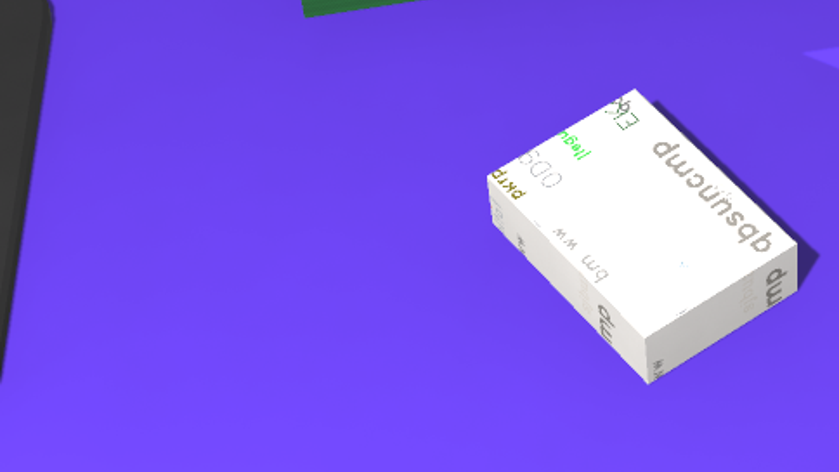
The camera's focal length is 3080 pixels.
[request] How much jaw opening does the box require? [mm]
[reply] 97
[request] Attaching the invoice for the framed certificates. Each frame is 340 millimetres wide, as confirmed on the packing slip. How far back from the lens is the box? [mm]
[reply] 1063
